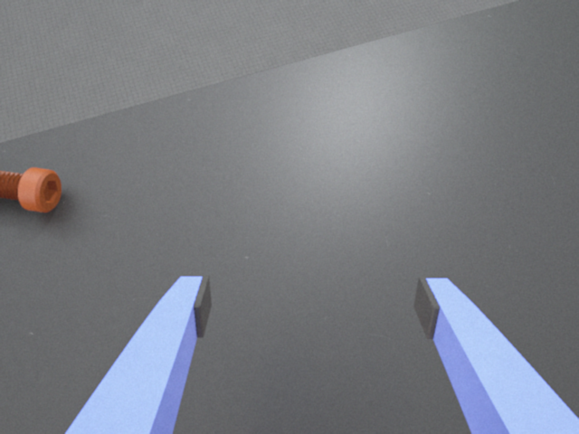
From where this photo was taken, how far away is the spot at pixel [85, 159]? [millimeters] 341 mm.
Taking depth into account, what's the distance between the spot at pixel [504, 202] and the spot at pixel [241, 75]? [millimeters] 976 mm.
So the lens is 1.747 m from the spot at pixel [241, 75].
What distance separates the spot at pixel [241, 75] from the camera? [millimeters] 1747 mm.
